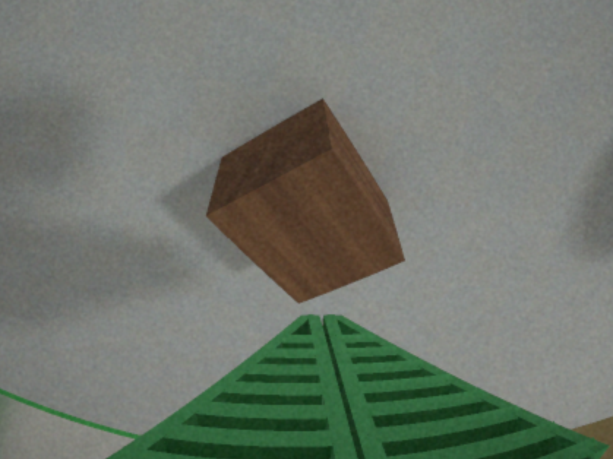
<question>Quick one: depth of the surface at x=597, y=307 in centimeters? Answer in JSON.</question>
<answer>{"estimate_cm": 21.7}</answer>
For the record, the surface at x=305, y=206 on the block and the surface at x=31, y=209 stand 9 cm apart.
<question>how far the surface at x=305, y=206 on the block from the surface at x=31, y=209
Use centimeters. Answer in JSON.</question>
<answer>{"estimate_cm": 9}</answer>
